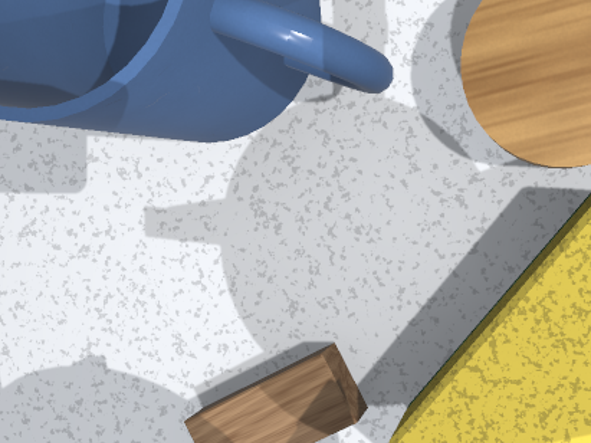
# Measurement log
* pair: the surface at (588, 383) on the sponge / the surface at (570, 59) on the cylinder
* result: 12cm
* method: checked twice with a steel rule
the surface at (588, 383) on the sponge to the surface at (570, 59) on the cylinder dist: 12cm.
